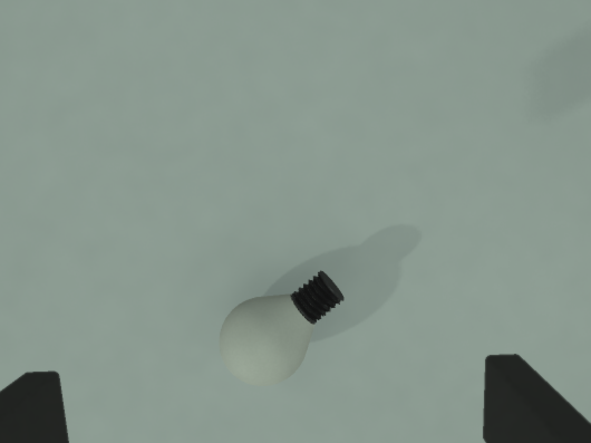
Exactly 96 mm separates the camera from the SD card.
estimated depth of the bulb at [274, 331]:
160 mm
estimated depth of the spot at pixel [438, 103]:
176 mm
